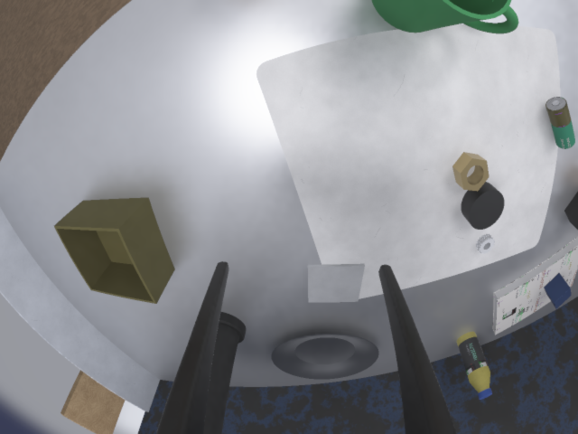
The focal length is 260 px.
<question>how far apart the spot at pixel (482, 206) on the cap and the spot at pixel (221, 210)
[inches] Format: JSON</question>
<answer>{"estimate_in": 13}</answer>
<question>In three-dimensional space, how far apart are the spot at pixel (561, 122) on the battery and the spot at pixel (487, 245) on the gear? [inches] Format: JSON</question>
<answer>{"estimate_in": 8}</answer>
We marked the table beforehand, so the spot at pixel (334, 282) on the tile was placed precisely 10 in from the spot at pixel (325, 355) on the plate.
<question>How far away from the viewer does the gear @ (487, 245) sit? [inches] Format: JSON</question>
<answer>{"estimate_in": 13}</answer>
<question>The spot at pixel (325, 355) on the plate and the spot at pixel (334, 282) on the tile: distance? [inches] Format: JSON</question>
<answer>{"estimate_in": 10}</answer>
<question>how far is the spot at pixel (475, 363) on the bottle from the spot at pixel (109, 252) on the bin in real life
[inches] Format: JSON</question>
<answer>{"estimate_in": 32}</answer>
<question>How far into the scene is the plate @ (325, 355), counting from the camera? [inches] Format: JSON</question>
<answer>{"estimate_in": 21}</answer>
